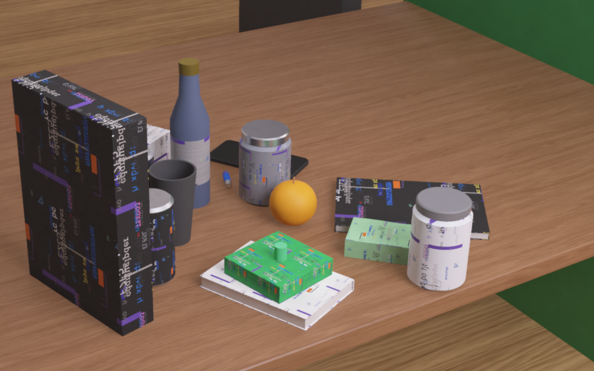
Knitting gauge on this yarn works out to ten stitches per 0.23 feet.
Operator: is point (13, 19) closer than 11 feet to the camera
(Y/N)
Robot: N
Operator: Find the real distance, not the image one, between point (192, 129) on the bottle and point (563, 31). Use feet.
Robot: approx. 3 feet
